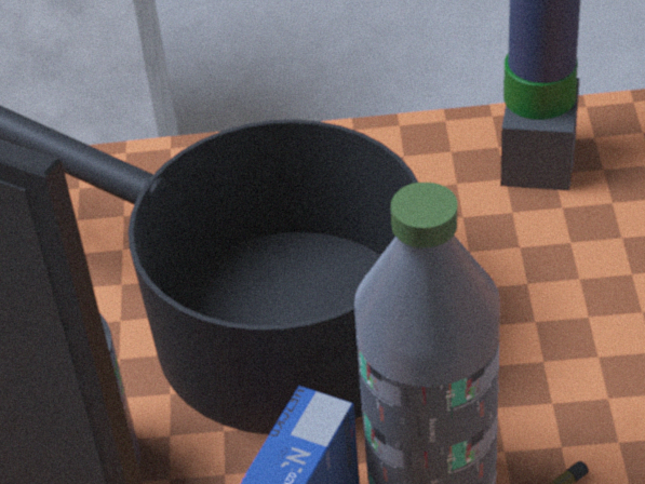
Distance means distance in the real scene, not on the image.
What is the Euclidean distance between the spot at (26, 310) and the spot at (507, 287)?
approx 52.8 centimeters
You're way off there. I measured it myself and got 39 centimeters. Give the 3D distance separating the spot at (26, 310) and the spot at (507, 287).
The answer is 39 centimeters.
